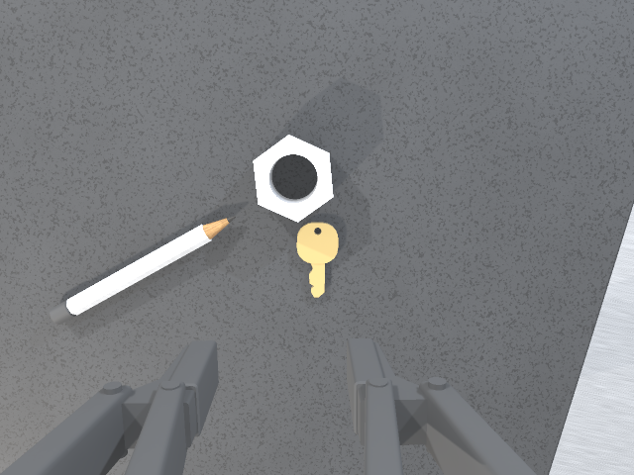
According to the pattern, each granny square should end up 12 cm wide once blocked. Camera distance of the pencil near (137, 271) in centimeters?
Approximately 29.7 cm.

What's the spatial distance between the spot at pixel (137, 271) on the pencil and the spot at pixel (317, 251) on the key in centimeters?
Roughly 9.8 cm in a straight line.

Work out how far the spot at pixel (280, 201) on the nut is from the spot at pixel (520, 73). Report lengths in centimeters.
That's roughly 14.2 cm.

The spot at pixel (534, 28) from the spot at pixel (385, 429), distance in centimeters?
I get 24.5 cm.

